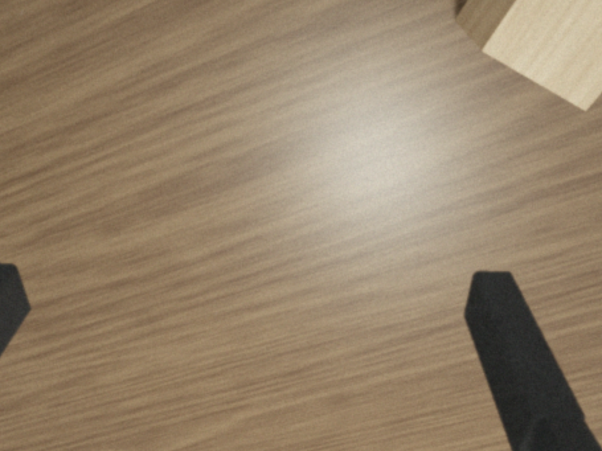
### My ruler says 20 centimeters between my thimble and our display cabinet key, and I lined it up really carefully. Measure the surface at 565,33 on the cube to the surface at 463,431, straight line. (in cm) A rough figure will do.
Just about 28 centimeters.

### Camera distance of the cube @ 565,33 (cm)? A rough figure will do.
I'd estimate 18 centimeters.

